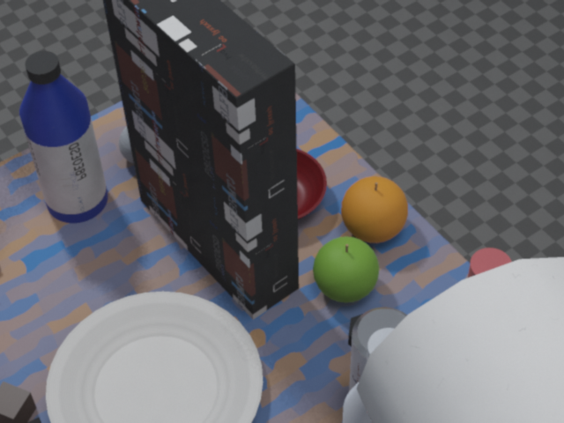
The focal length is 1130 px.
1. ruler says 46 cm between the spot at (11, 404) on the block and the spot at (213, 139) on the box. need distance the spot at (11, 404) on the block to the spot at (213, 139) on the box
46 cm
